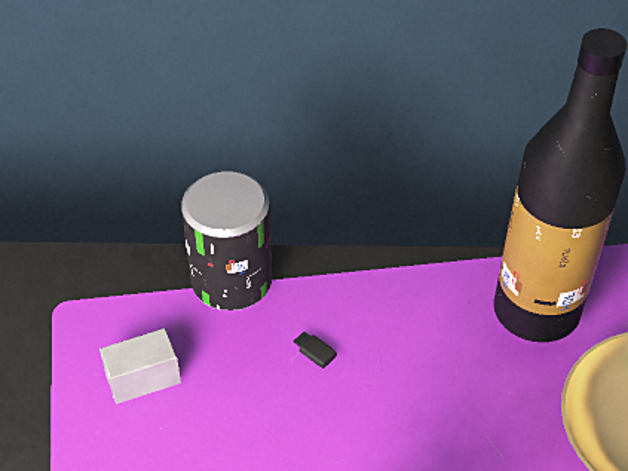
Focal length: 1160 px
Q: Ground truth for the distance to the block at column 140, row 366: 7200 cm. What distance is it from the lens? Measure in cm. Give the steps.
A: 7200 cm can't be right, so I'll go by the picture.
True span ≈ 5.7 cm
Opposite edges: (108, 376), (174, 354)
Span in pixels = √((174 − 108)² + (376 − 354)²) = 70 px
Distance from the camera = focal length × true span ÷ span in pixels = 1160 × 5.7 ÷ 70 = 94.5 cm
